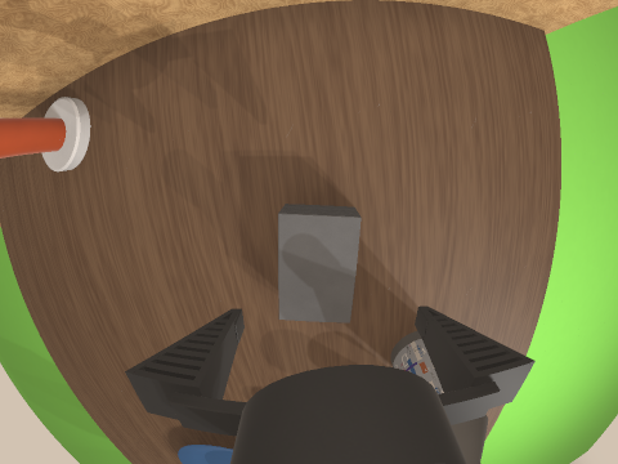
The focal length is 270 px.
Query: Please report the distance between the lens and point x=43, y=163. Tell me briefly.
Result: I'd estimate 240 millimetres.
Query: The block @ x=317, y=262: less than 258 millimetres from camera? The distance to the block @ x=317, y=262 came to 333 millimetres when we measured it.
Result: nope
